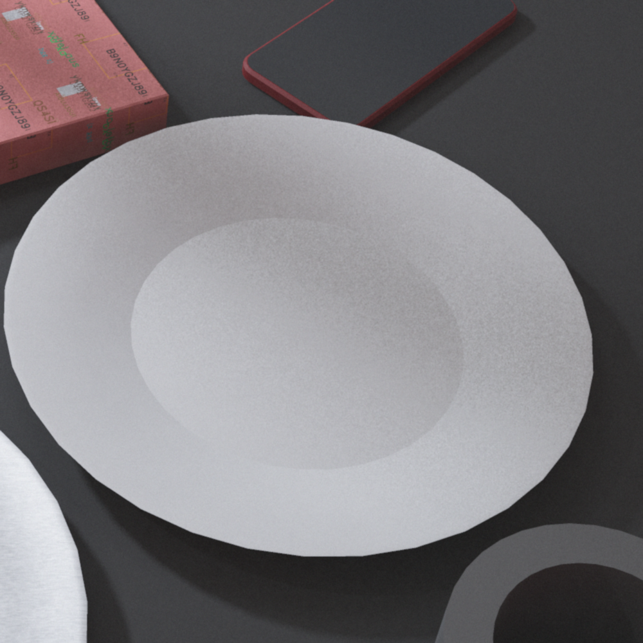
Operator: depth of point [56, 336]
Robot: approximately 73.6 centimetres
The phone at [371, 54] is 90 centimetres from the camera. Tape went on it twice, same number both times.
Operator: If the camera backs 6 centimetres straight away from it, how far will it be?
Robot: 96 centimetres
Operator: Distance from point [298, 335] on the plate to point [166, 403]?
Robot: approximately 7 centimetres
